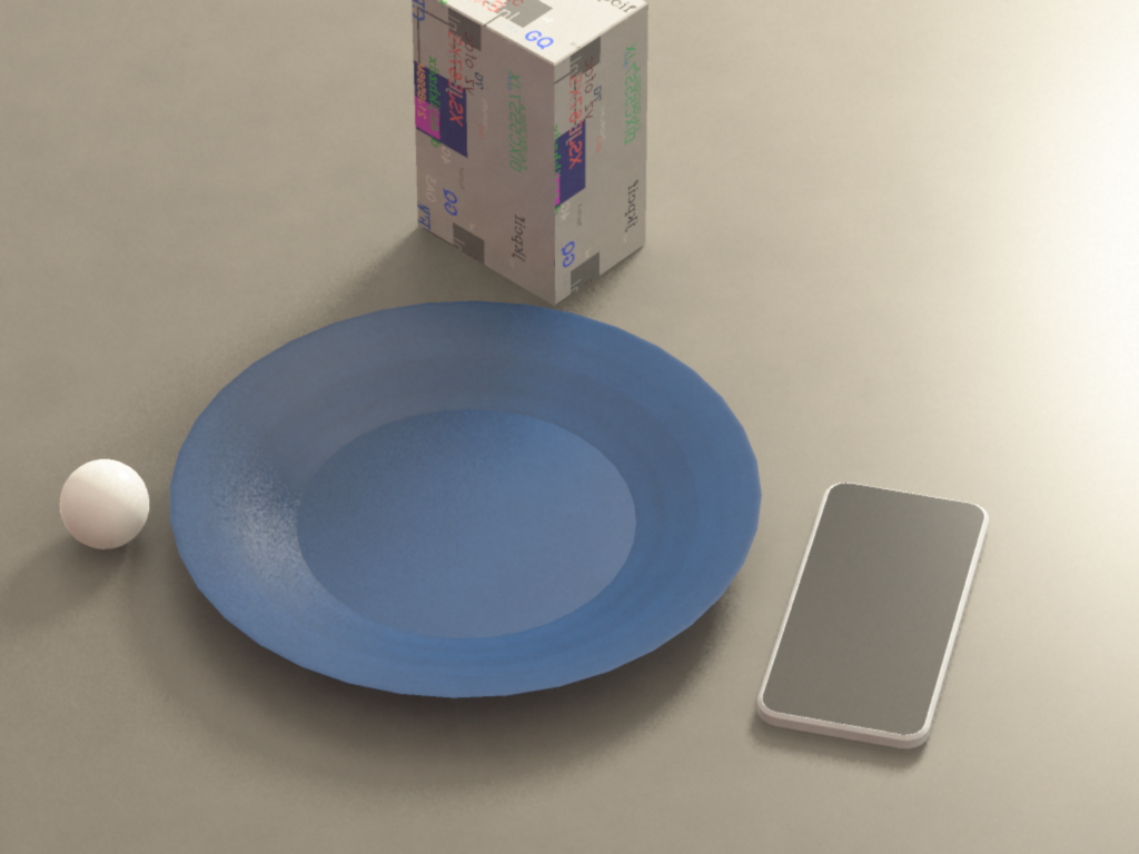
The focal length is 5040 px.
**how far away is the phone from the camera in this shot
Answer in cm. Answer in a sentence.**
That's 221 cm.

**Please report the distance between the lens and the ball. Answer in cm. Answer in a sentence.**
It's roughly 223 cm from the lens.

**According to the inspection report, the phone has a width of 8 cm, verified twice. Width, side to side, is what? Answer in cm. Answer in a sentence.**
It's 8 cm, as stated.

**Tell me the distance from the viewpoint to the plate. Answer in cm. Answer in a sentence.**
That's 240 cm.

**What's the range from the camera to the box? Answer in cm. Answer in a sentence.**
The depth is 246 cm.

